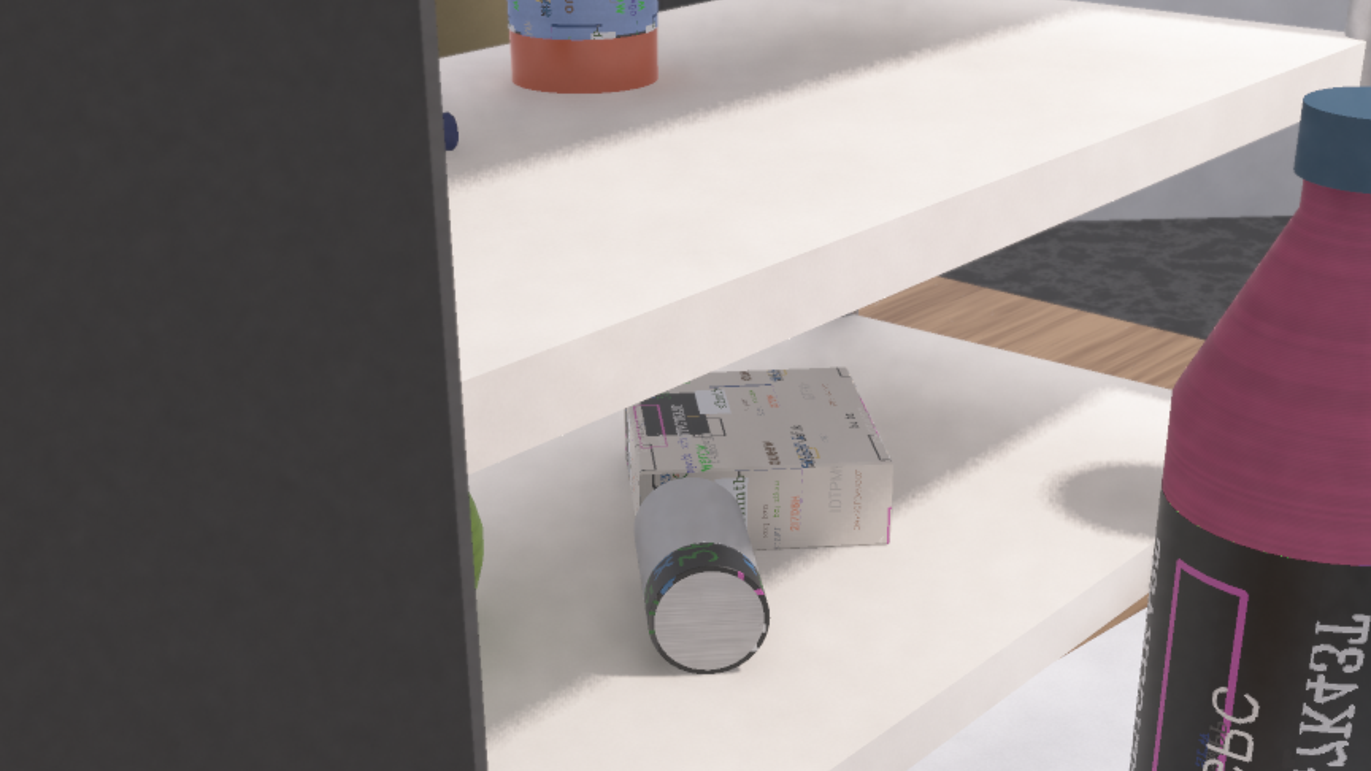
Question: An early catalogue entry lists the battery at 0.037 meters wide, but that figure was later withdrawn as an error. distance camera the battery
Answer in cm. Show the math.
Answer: Real span: about 3.1 cm
Endpoints: (644, 591), (753, 560)
Span in pixels = sqrt((753 - 644)^2 + (591 - 560)^2) = 113 px
Focal length: about 1900 px
Depth = focal length * real span / span in pixels = 1900 * 3.1 / 113 = 52.1 cm
